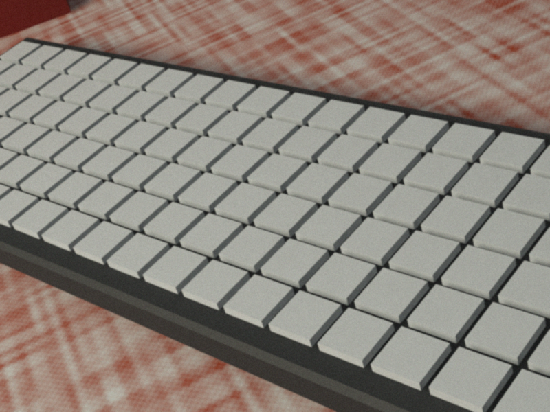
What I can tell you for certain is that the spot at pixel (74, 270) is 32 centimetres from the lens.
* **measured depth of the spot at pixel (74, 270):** 32 centimetres.
